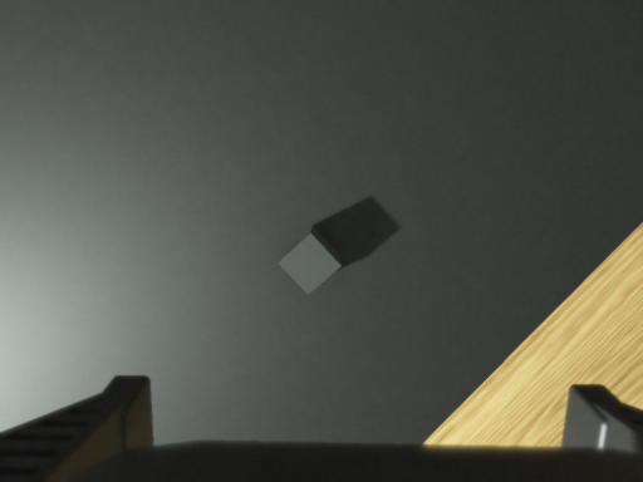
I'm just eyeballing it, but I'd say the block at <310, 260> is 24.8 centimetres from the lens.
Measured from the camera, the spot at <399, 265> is 36.8 centimetres away.
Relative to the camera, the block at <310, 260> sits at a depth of 33.8 centimetres.
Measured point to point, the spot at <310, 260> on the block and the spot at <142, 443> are 23.1 centimetres apart.
